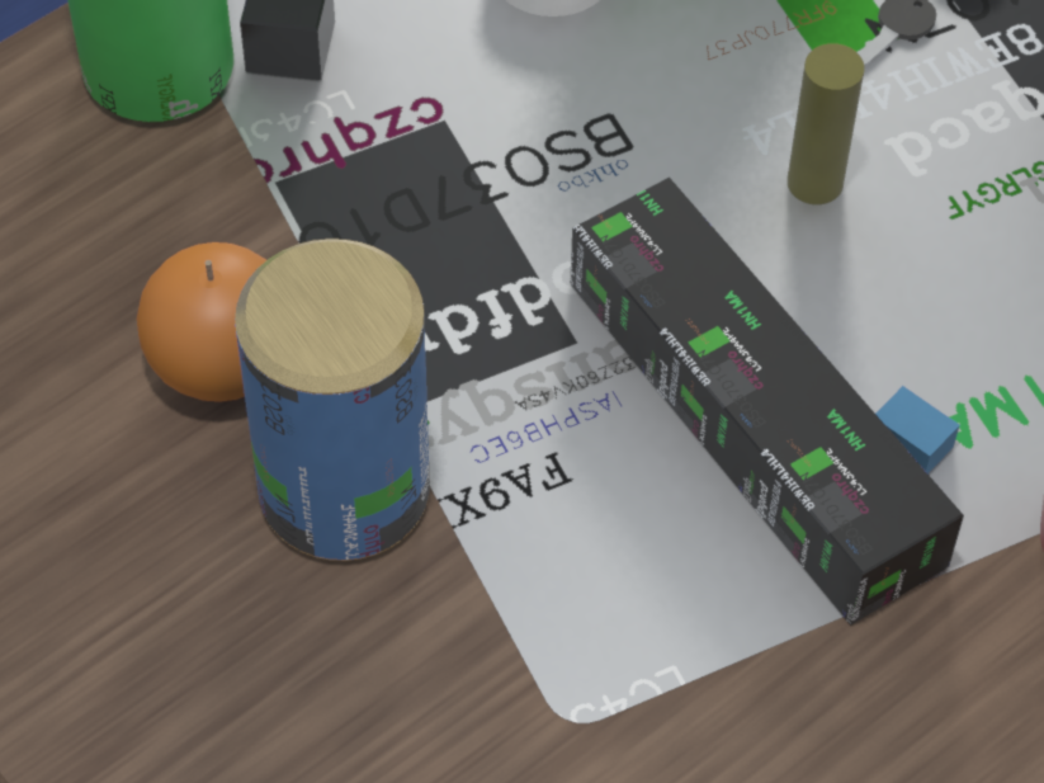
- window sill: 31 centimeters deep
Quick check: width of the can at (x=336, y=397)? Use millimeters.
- For the can at (x=336, y=397), the width is 64 mm.
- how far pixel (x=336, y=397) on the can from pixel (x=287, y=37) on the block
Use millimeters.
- The Euclidean distance from pixel (x=336, y=397) on the can to pixel (x=287, y=37) on the block measures 259 mm.
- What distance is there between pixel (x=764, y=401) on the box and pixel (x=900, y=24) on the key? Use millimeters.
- Straight-line distance, pixel (x=764, y=401) on the box to pixel (x=900, y=24) on the key: 234 mm.
